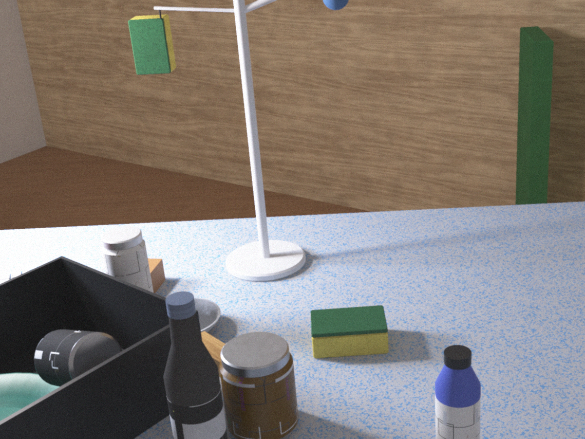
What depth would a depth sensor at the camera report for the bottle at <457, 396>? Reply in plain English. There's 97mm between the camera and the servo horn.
Estimated at 934mm.
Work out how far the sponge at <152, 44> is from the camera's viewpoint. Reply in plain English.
Its depth is about 1354mm.
